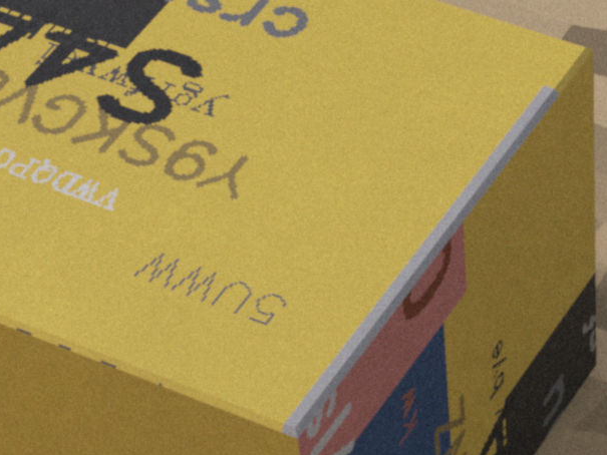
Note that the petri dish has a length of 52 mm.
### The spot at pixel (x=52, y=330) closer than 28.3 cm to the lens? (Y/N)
N

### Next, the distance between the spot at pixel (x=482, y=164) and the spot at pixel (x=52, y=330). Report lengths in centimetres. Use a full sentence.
A straight line from the spot at pixel (x=482, y=164) to the spot at pixel (x=52, y=330) would be 6.2 cm long.

